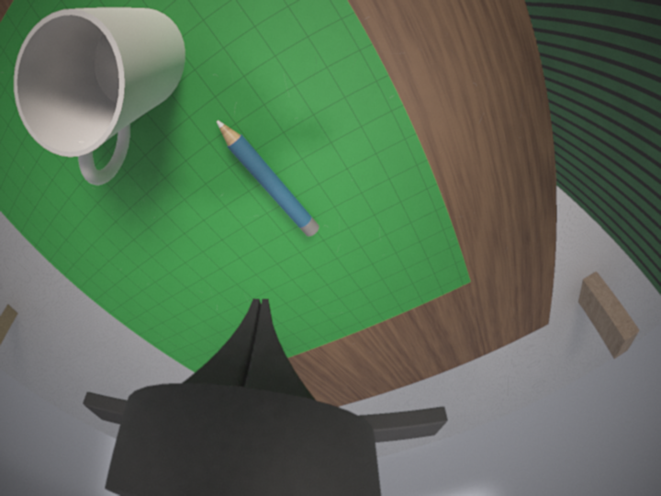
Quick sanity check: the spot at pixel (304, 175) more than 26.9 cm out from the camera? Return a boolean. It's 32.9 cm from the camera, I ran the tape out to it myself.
True
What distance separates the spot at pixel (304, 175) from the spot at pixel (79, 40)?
26.7 cm.
